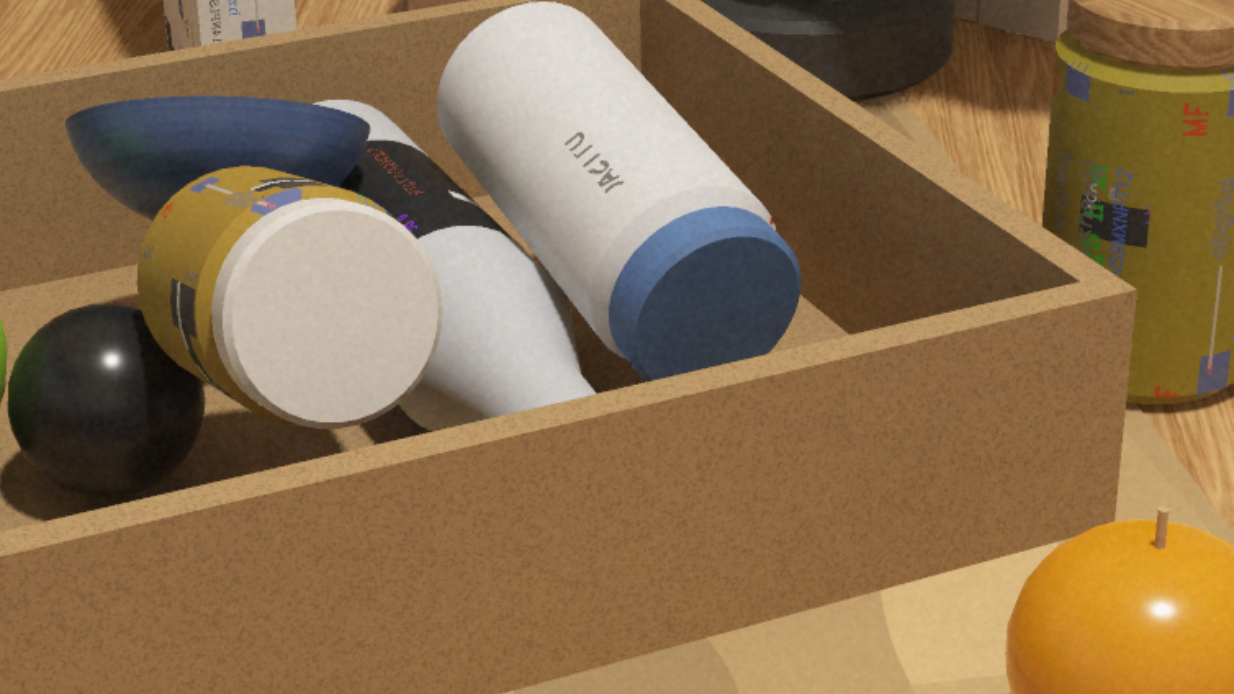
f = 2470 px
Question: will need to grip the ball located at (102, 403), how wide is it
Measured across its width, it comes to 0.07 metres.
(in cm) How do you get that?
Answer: Real size = 7.0 cm (given)
There's nothing to calculate: the width is 7.0 cm.
